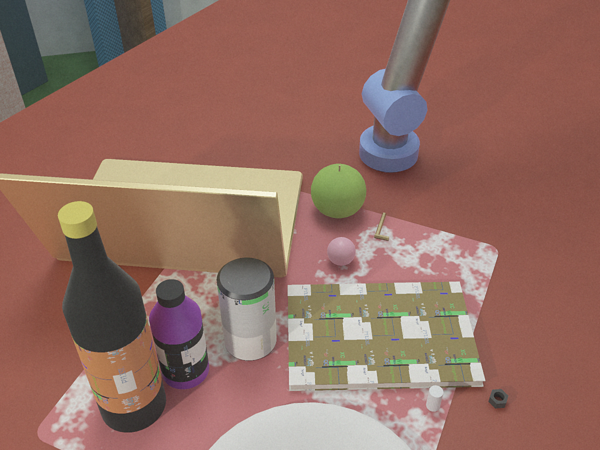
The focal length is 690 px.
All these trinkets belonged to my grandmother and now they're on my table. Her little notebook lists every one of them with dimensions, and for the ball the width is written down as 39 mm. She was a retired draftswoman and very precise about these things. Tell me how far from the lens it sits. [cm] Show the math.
Physical size ~ 3.9 cm, as given
Opposite edges: (327, 251), (355, 251)
Apparent size = 355 - 327 = 28 px
Depth = focal length * physical size / apparent size = 690 * 3.9 / 28 = 96.1 cm
